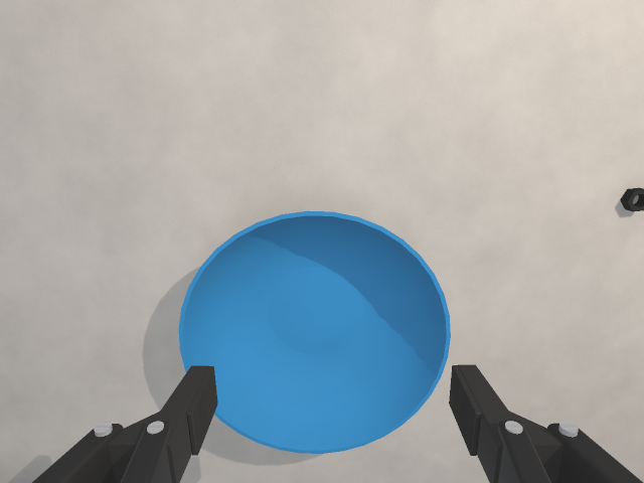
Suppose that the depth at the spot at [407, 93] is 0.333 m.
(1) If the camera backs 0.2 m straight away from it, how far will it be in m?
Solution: It works out to 0.533 m.
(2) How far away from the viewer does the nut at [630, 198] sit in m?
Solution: 0.351 m.
